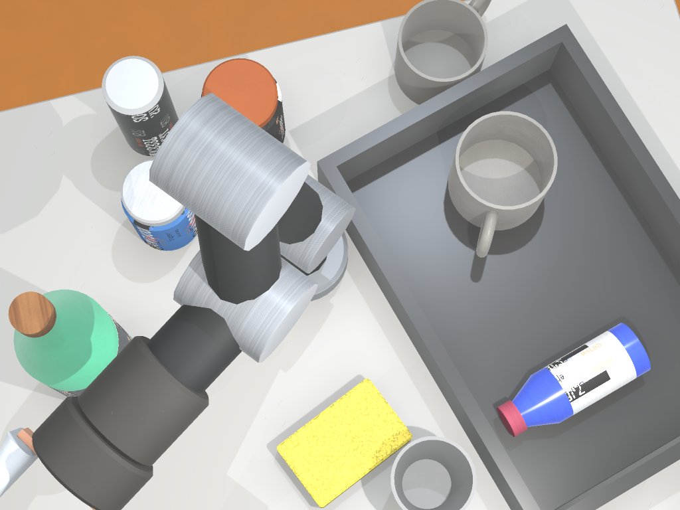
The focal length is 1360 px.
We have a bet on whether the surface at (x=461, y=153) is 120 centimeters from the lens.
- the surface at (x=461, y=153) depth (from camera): 126.5 centimeters
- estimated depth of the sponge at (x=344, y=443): 120.2 centimeters
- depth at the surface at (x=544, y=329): 124.8 centimeters
